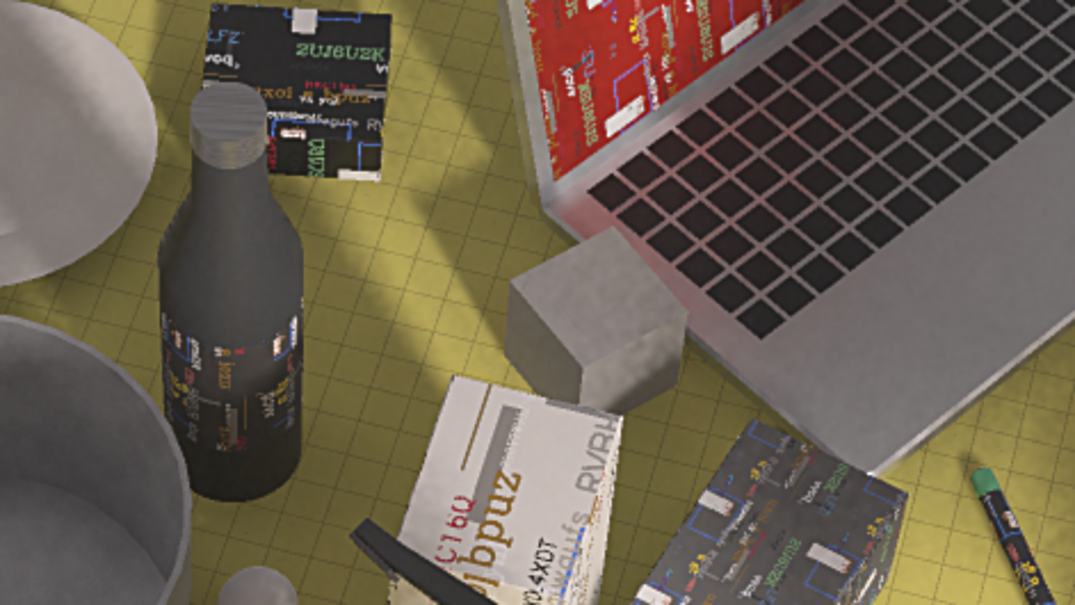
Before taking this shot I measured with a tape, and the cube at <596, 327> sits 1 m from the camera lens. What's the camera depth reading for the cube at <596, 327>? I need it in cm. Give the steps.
Distance from the camera = 100.0 cm, as given
Answer: 100.0 cm
